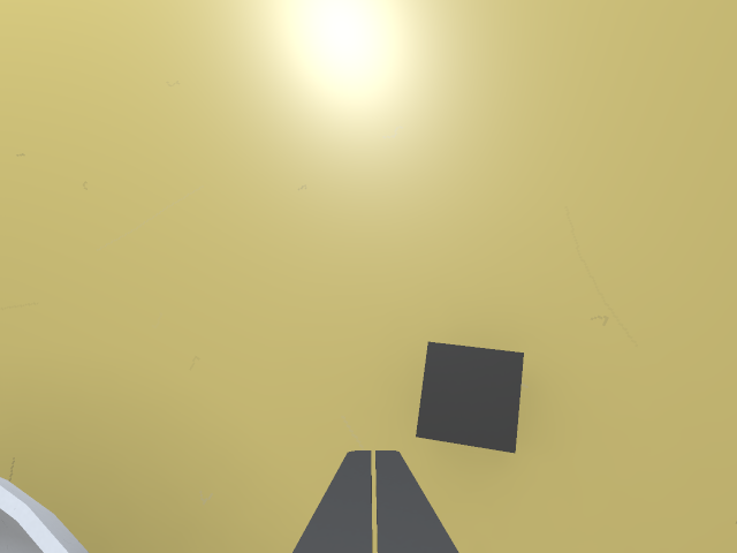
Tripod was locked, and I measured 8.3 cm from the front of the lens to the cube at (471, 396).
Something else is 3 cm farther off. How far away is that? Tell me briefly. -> That comes to 11.3 cm.
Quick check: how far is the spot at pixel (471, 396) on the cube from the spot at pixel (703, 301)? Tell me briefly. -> It comes to 4.3 cm.
